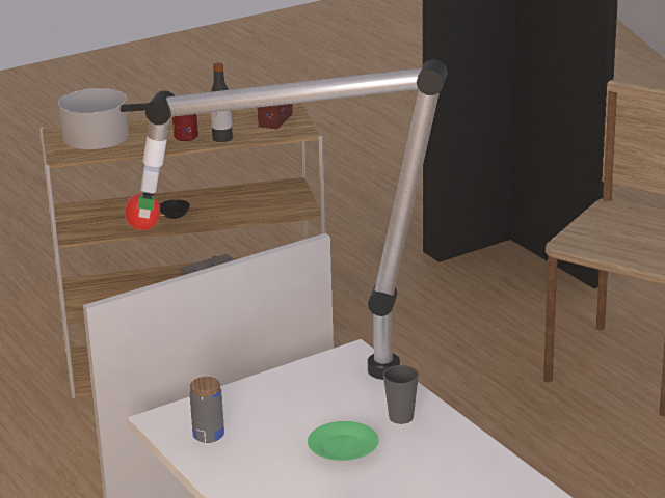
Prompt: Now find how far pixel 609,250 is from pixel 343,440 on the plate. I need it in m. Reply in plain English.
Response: Taking depth into account, pixel 343,440 on the plate and pixel 609,250 are 1.59 meters apart.

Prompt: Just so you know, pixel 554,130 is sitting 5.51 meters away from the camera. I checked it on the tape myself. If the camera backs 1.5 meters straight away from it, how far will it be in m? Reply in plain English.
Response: That would be 7.01 meters.

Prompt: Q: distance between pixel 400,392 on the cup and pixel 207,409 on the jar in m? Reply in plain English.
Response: The Euclidean distance from pixel 400,392 on the cup to pixel 207,409 on the jar measures 0.41 meters.

